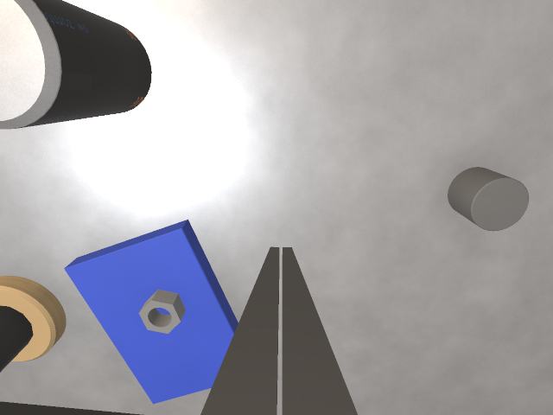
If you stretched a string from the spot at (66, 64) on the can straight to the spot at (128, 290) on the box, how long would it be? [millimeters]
about 208 mm
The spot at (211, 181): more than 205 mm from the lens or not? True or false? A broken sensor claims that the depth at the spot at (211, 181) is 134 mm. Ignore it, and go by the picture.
true
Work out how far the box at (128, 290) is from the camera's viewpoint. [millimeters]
about 298 mm
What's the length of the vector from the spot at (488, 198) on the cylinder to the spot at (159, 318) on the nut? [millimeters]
about 295 mm
